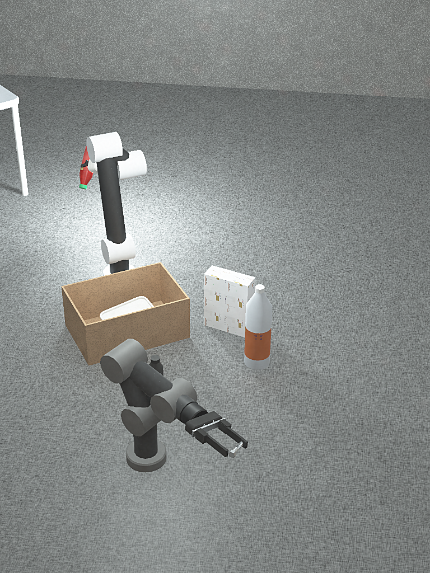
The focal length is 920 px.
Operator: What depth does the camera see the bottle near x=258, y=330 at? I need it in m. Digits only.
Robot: 3.06
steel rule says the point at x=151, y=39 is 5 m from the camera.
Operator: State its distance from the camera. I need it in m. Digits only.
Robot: 5
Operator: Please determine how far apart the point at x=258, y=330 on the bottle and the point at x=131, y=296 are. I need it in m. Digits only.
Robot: 0.57
